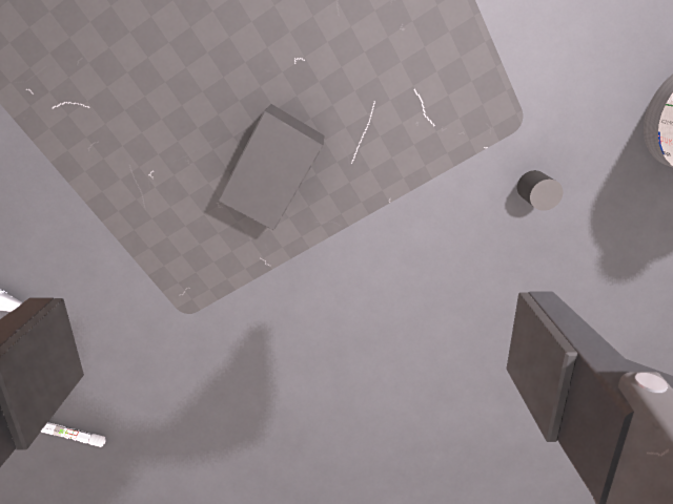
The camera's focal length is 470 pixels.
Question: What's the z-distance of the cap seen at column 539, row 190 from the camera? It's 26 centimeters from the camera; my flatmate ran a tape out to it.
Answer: 26 centimeters

